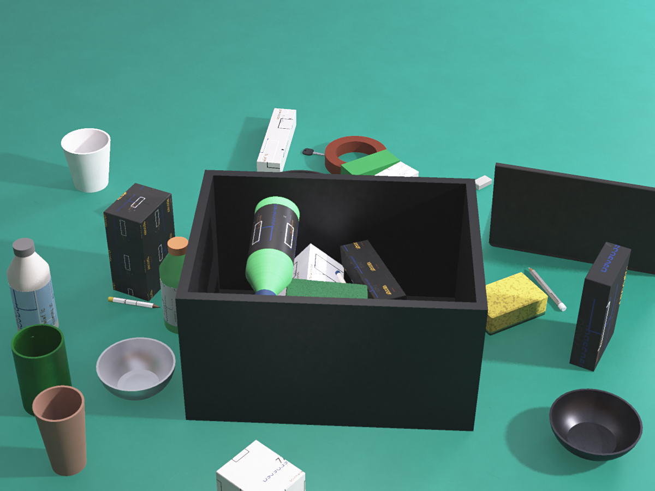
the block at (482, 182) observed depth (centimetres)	210
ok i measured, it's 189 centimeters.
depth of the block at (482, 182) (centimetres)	189
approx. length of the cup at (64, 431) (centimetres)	11
